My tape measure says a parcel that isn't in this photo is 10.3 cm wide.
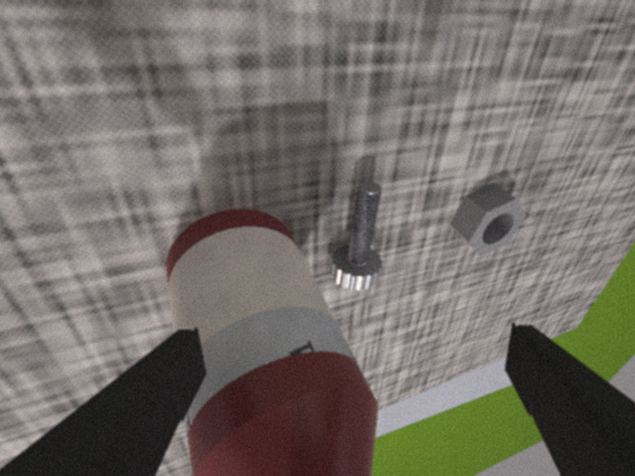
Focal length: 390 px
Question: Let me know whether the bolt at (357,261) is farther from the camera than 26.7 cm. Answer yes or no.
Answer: No

